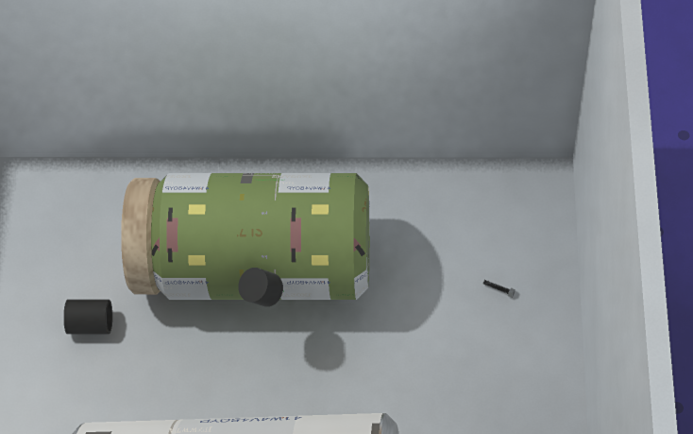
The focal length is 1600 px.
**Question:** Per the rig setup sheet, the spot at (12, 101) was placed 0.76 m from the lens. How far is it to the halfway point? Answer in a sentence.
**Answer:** It works out to 0.38 m.

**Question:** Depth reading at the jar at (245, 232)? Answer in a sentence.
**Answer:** The range from the camera to the jar at (245, 232) is 0.708 m.

